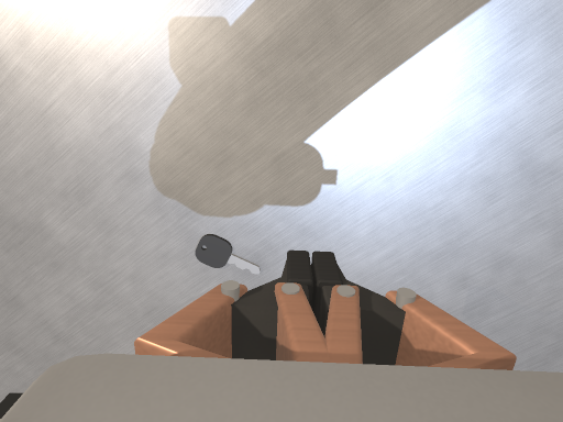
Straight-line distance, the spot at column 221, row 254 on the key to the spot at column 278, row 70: 13.7 cm.
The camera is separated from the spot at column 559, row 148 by 21.8 cm.
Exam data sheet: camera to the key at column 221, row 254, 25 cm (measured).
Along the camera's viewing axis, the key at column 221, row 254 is 25 cm out.
